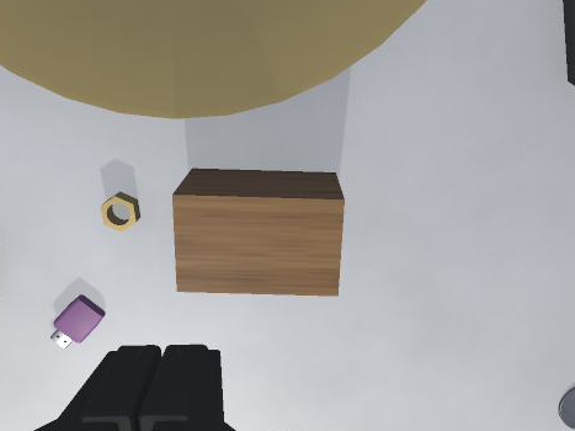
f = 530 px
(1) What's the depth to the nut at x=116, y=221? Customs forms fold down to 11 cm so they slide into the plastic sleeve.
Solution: 20.8 cm
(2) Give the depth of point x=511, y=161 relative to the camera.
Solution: 20.3 cm
